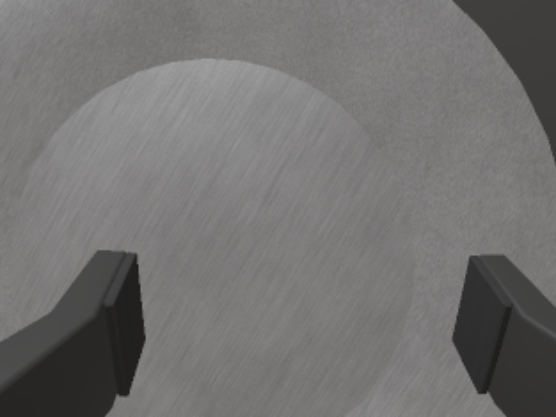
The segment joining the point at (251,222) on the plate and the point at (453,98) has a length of 8 cm.
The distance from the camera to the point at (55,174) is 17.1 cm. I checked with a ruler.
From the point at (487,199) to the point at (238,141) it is 8.1 cm.
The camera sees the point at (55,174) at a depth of 17.1 cm.
